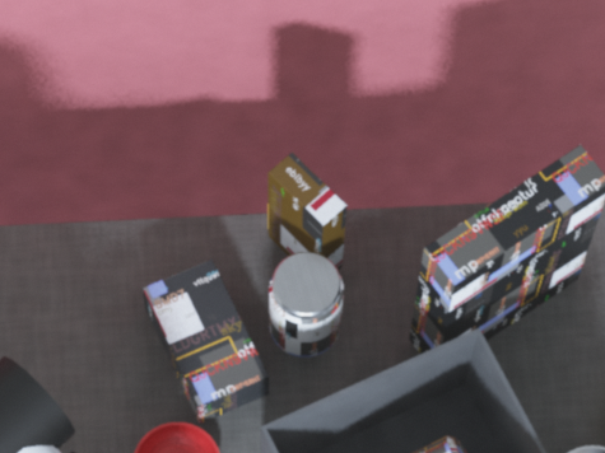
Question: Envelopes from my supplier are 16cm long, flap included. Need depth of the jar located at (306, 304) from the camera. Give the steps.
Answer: True span ≈ 8.0 cm
Endpoints: (269, 304), (341, 304)
Span in the image = 341 - 269 = 72 px
Focal length ≈ 2300 px
Depth = focal length * true span / span in the image = 2300 * 8.0 / 72 = 255.6 cm
